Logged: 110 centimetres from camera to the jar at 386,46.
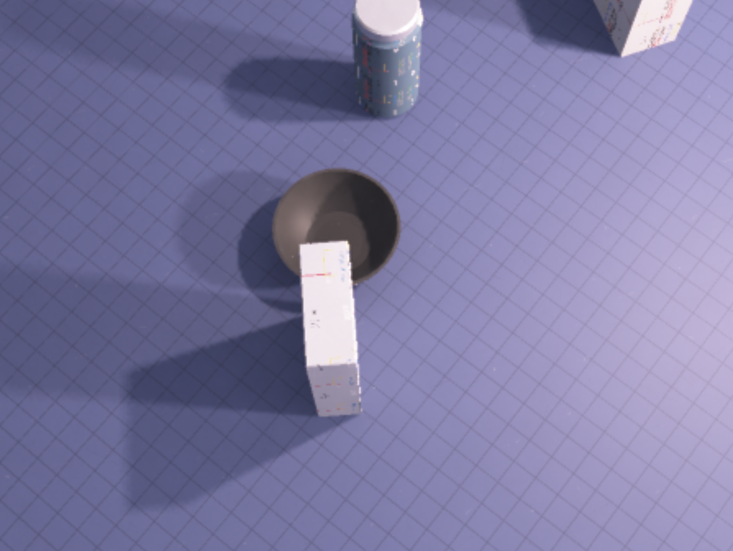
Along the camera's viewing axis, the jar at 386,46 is 110 centimetres out.
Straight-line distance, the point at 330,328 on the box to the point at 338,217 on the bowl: 26 centimetres.
